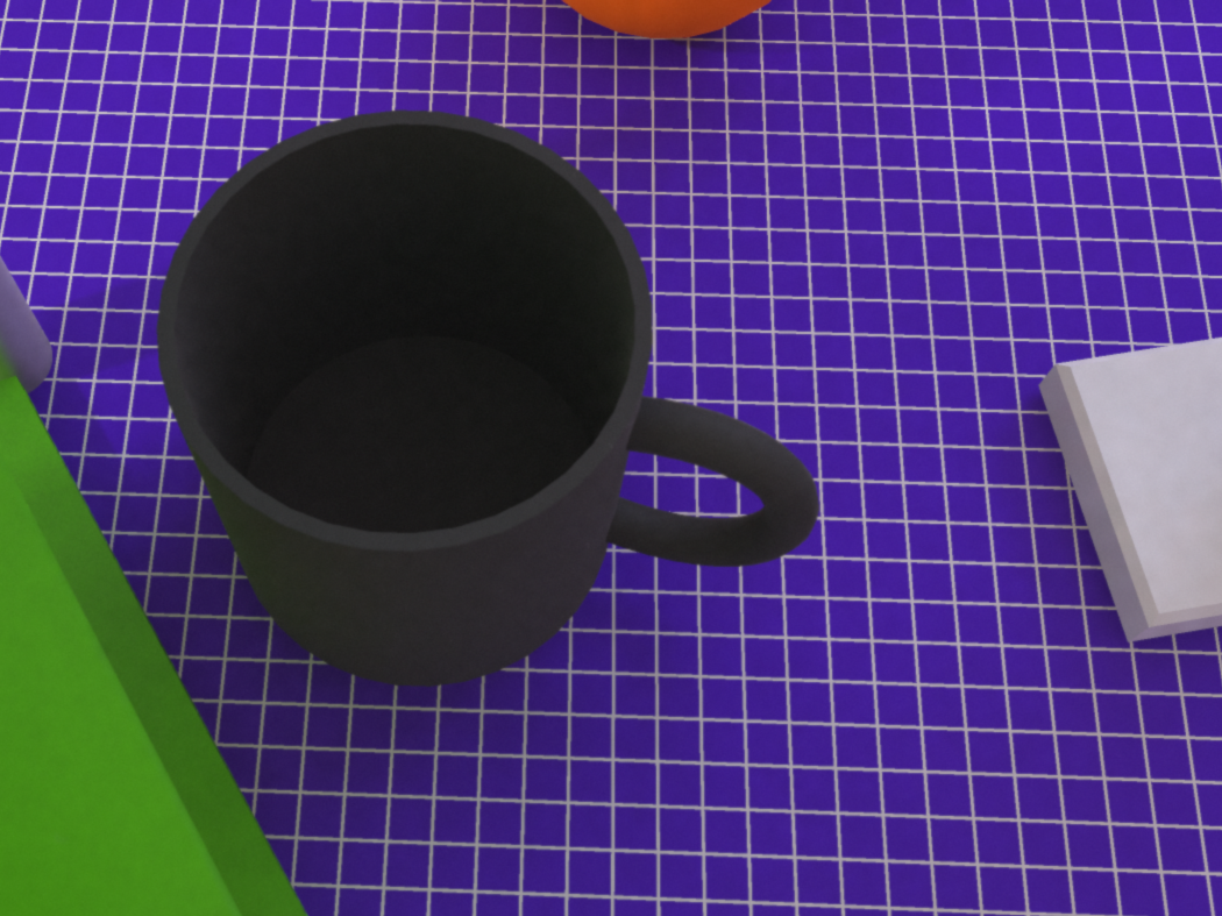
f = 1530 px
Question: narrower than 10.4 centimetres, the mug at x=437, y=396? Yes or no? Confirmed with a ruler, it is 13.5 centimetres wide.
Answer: no

